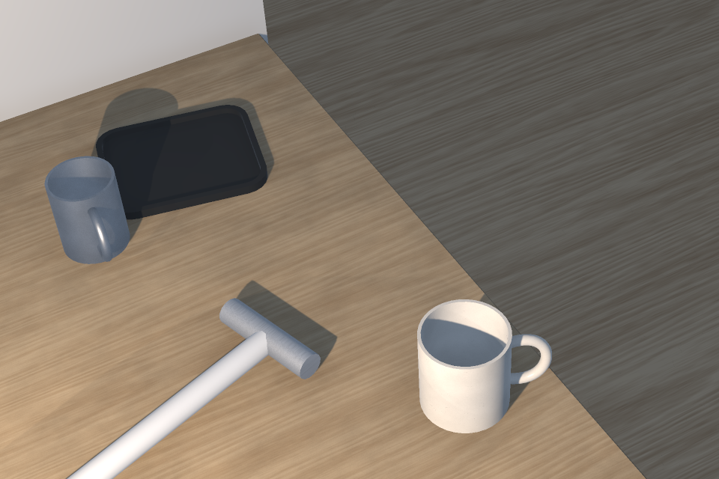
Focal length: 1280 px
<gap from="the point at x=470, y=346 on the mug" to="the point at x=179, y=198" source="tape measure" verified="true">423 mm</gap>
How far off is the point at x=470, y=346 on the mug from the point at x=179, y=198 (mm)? 423
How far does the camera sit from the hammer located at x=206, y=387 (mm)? 1279
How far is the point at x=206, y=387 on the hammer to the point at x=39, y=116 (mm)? 559
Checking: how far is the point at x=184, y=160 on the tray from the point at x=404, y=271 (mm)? 335
